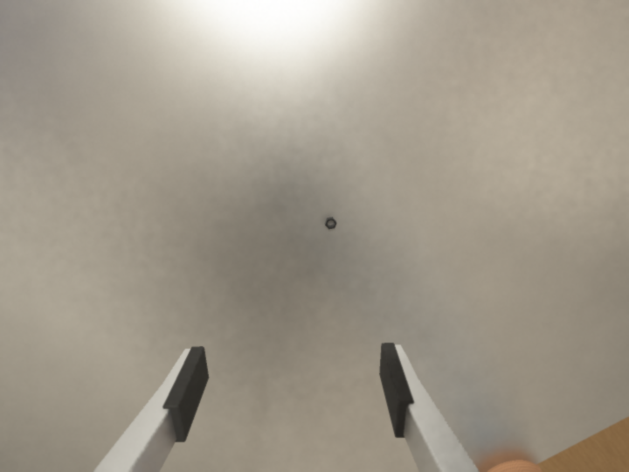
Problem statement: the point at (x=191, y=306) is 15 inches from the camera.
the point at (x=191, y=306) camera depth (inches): 15
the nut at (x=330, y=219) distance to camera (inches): 13.6
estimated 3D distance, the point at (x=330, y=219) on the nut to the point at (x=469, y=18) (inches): 8.1
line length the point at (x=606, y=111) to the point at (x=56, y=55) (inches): 18.9
